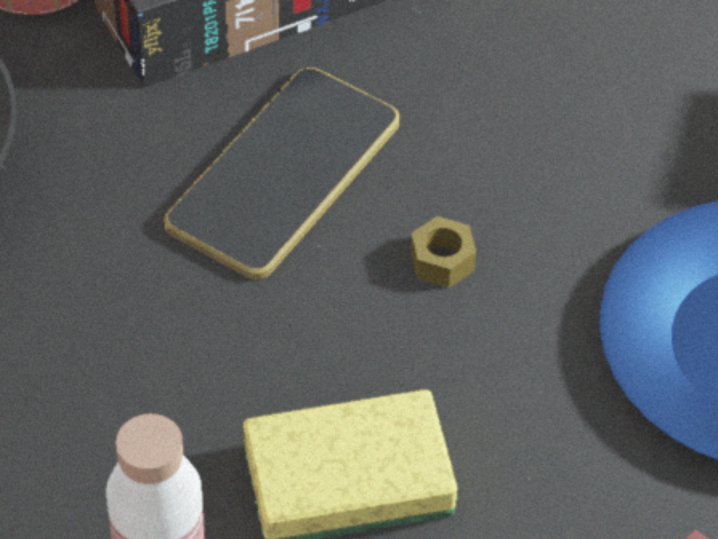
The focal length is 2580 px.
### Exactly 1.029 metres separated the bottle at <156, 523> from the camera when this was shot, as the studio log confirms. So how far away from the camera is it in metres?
The camera is 1.029 metres from the bottle at <156, 523>.

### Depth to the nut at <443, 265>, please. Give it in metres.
The camera is 1.197 metres from the nut at <443, 265>.

